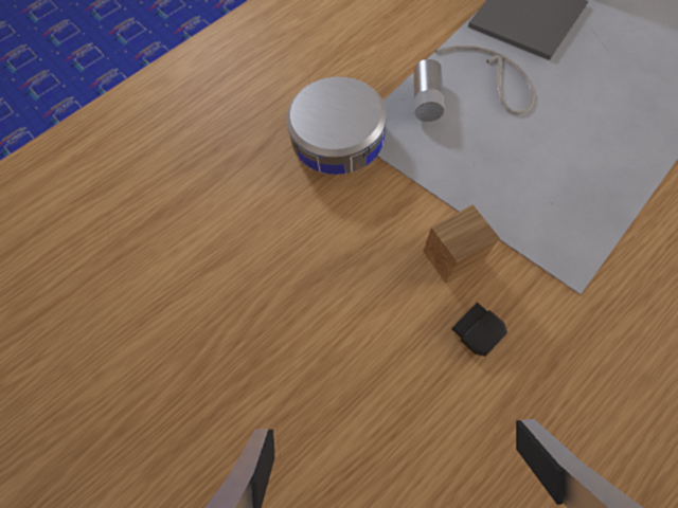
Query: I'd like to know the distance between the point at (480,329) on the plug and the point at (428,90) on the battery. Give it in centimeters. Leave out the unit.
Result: 21
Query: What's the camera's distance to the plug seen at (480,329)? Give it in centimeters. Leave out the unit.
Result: 30.7
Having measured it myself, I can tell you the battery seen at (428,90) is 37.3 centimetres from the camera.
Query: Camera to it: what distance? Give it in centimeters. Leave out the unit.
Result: 37.3
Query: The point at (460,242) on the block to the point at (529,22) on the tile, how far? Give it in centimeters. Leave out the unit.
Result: 27.9
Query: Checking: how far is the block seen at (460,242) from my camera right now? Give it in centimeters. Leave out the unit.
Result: 29.6
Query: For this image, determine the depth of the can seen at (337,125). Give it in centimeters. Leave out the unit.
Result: 35.2
